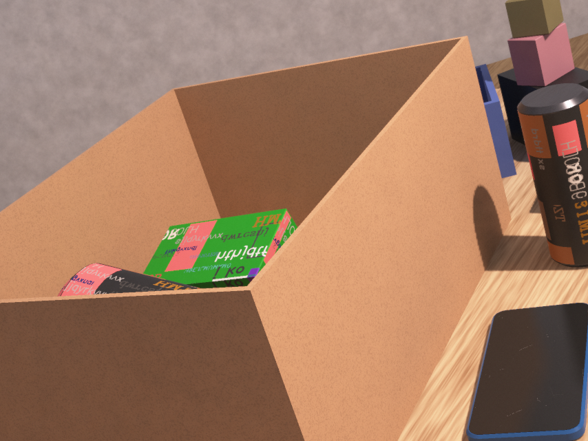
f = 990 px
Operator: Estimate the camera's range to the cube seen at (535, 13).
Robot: Approx. 924mm.
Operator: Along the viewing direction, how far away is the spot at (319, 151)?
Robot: Approx. 922mm.
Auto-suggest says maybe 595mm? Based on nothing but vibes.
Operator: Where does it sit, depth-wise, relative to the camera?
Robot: Approx. 922mm.
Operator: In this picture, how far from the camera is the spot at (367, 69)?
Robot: Approx. 861mm.
